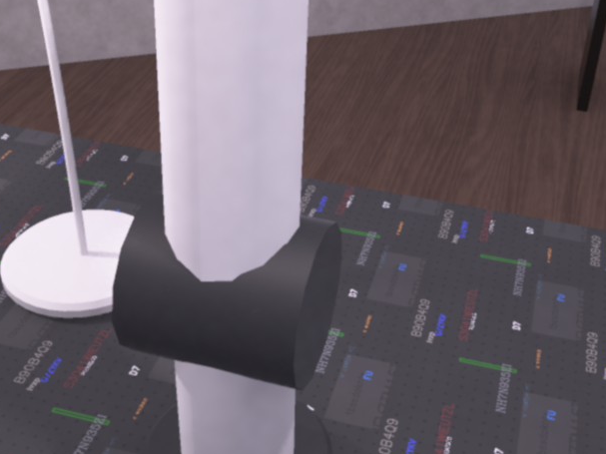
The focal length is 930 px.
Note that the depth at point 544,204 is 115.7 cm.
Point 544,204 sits 115.7 cm from the camera.
